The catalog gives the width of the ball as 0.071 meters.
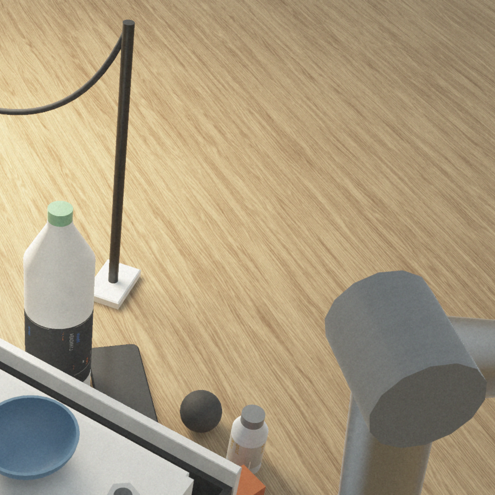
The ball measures 0.071 meters across.
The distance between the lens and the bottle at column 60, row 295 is 1.493 meters.
